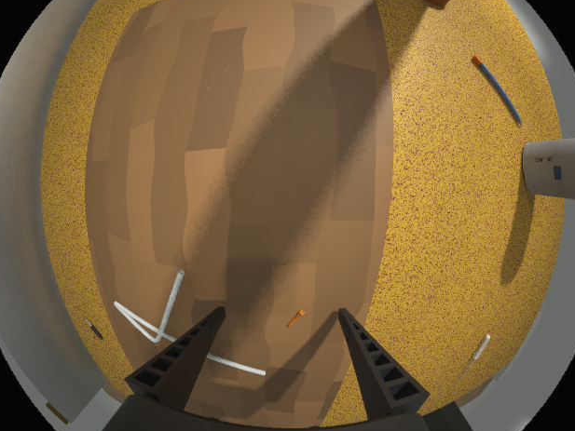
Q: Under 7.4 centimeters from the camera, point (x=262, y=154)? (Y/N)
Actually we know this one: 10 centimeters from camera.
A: N.
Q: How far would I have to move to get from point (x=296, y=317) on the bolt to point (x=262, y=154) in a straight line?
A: 9.7 centimeters.
